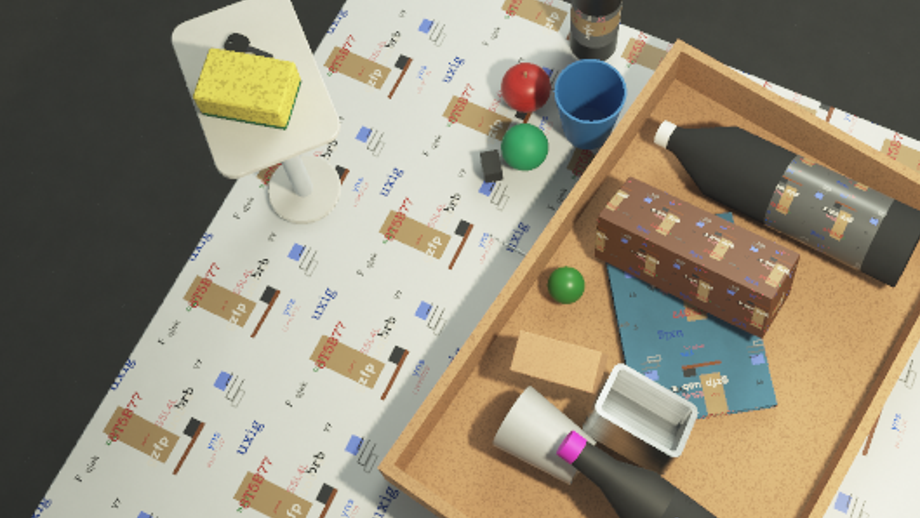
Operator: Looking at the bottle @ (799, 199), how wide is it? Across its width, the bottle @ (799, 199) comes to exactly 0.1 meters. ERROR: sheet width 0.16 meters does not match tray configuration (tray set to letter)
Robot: 0.1 meters
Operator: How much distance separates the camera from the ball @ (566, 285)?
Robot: 1.561 meters
